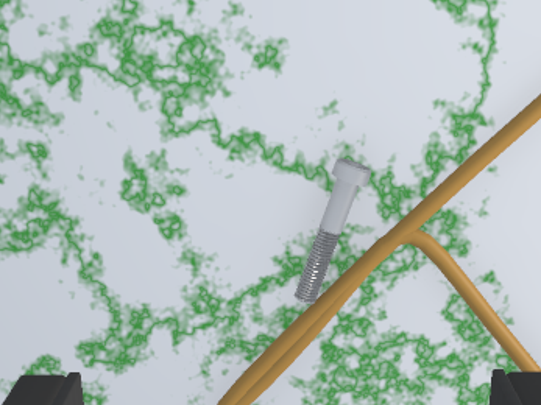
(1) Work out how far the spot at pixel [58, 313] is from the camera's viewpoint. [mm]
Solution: approximately 289 mm
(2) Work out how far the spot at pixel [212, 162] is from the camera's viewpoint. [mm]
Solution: approximately 276 mm
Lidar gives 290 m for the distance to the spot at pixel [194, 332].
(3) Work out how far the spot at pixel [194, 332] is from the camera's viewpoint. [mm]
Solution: That 290 m doesn't fit this picture. I'd estimate 291 mm.
